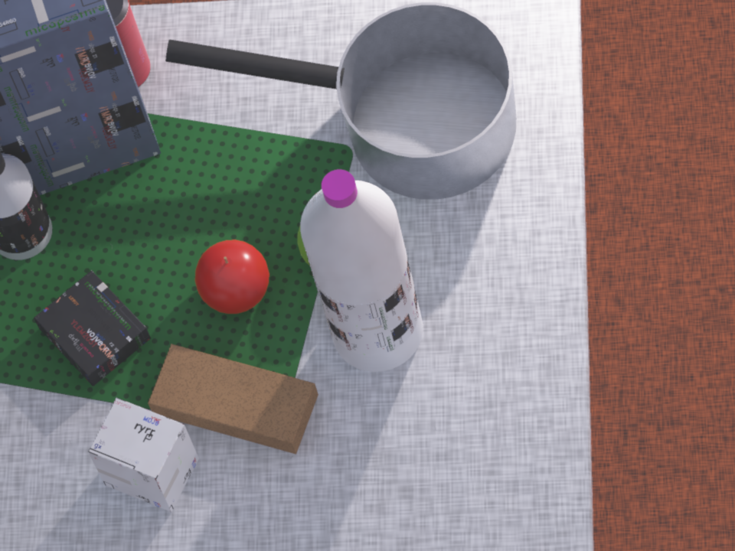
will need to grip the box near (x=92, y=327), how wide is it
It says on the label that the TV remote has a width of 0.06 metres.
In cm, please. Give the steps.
Depth: about 308.0 cm
Endpoints: (61, 295), (123, 361)
Size in pixels = sqrt((123 - 61)^2 + (361 - 295)^2) = 91 px
Focal length: about 3190 px
Actual size = depth * size in pixels / focal length = 308.0 * 91 / 3190 = 8.8 cm
